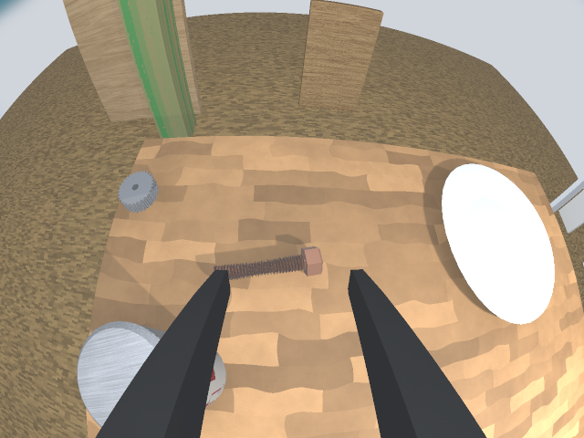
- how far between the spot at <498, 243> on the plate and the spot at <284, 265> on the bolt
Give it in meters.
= 0.3
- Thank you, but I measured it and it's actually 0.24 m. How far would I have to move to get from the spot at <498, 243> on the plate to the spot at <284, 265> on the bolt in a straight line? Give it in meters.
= 0.24
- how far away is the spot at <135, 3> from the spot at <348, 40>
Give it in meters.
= 1.01
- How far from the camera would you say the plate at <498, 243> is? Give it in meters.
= 0.22
